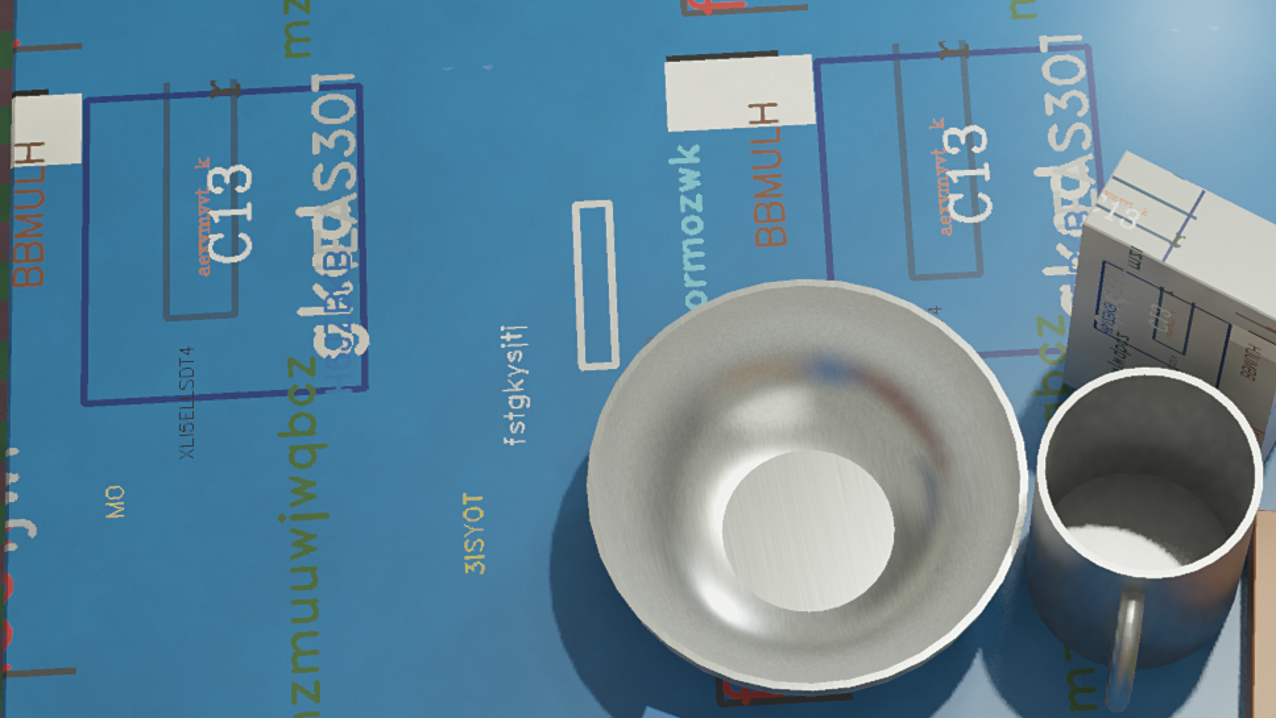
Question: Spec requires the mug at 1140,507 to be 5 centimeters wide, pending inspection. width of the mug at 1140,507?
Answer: 9 centimeters.

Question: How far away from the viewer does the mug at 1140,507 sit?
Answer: 188 centimeters.

